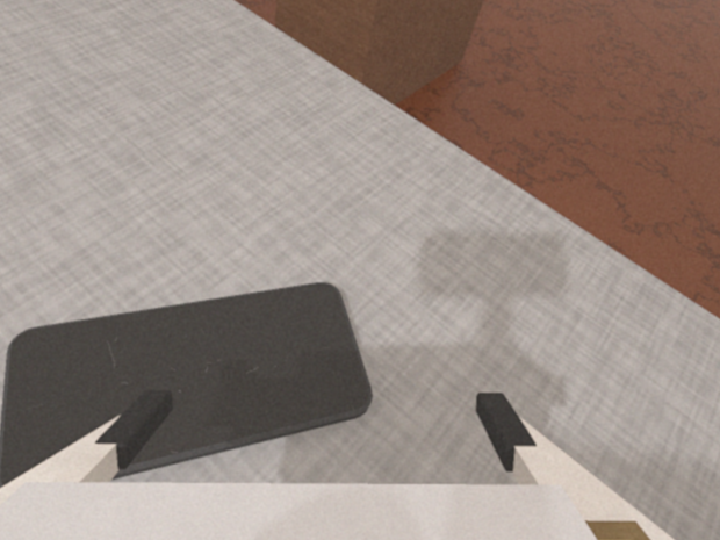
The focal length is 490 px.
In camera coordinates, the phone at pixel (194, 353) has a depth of 8 inches.
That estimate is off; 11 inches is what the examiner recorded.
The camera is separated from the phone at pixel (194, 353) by 11 inches.
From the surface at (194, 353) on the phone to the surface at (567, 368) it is 9 inches.
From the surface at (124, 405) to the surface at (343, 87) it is 13 inches.
